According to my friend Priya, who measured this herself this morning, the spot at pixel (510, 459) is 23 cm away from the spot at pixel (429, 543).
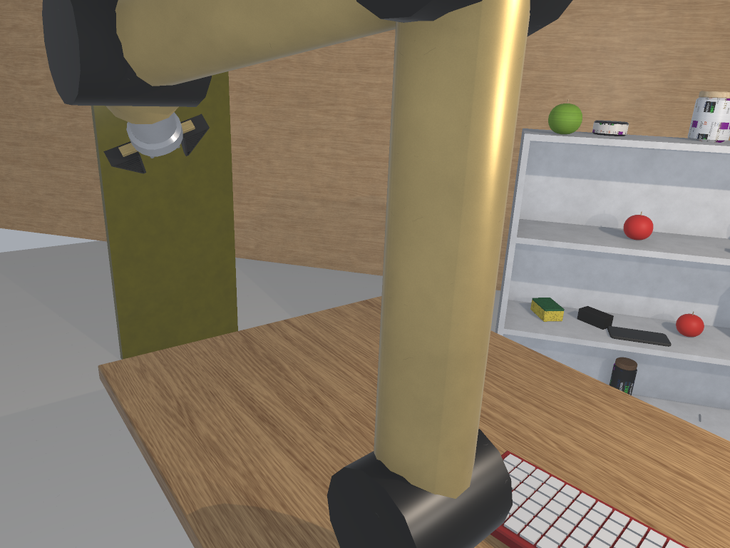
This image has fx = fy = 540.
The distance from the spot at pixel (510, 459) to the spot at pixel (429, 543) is 23 cm.
